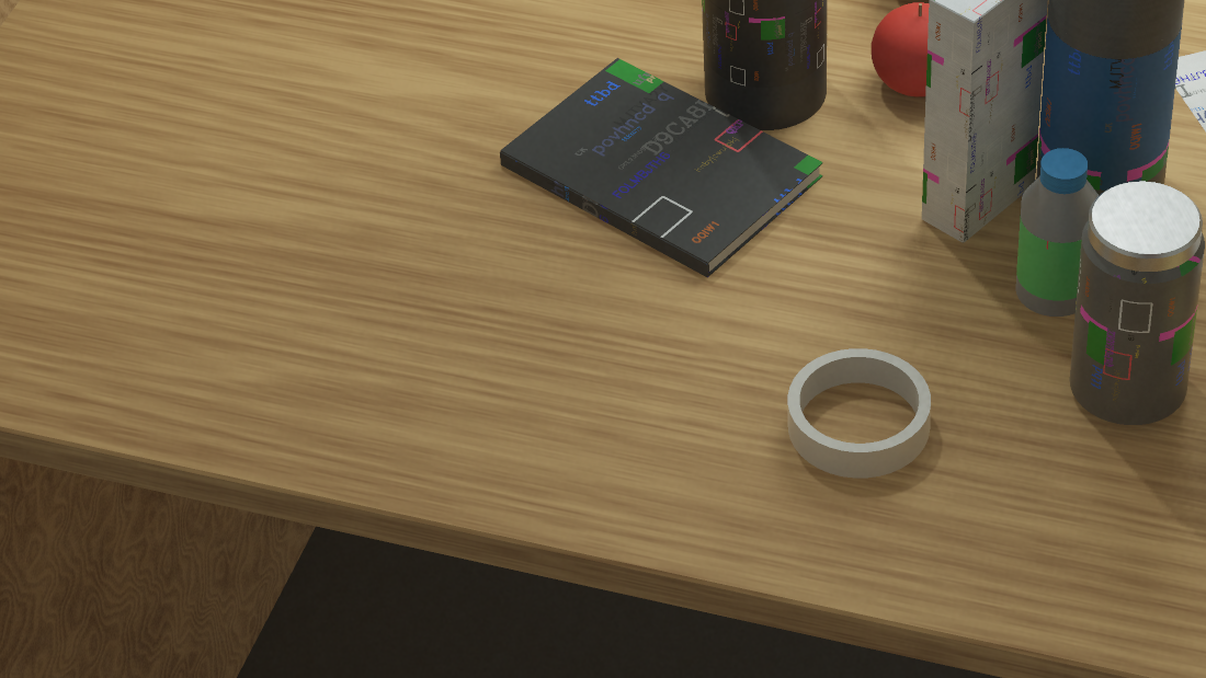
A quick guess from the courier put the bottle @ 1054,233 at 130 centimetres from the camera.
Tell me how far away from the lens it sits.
I'd estimate 194 centimetres.
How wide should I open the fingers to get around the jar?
Probably around 7 centimetres.
